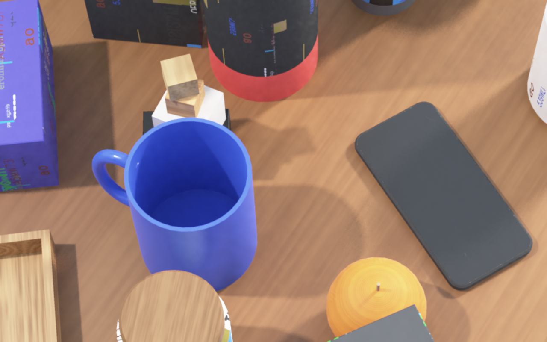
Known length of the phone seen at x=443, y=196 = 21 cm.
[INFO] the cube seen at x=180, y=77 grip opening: 3.1 cm.
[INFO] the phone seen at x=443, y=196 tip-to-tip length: 21 cm.
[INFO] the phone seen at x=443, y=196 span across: 10.3 cm.
